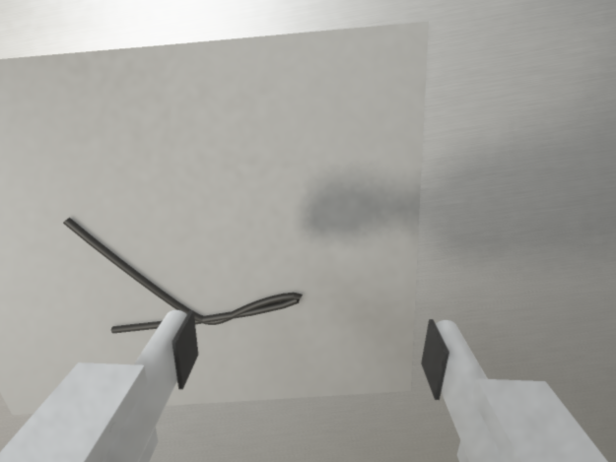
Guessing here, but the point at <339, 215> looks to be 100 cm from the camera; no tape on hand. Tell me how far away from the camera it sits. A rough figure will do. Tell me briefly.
In camera coordinates, the point at <339, 215> has a depth of 25 cm.
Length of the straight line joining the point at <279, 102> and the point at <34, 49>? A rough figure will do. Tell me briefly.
The straight-line distance between the point at <279, 102> and the point at <34, 49> is 14 cm.
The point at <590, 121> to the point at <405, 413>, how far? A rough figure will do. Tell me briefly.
The 3D distance between the point at <590, 121> and the point at <405, 413> comes to 27 cm.
